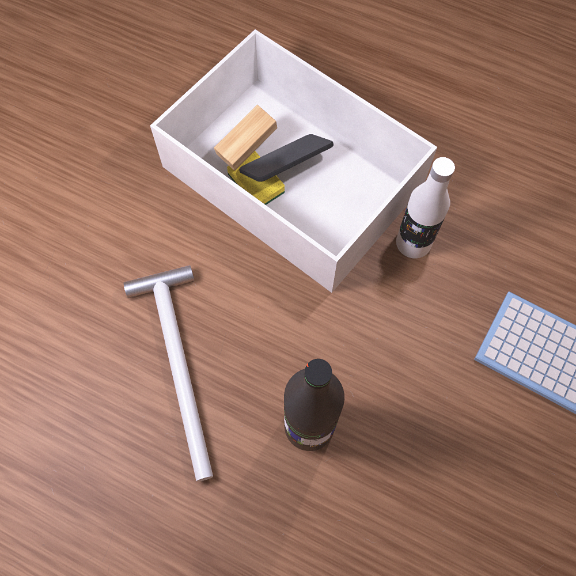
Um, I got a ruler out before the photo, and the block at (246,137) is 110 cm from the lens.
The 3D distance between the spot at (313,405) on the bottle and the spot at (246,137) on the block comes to 51.5 cm.
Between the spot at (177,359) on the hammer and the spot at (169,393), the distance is 5.4 cm.
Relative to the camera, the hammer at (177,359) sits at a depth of 99.8 cm.
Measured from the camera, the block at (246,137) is 110 cm away.
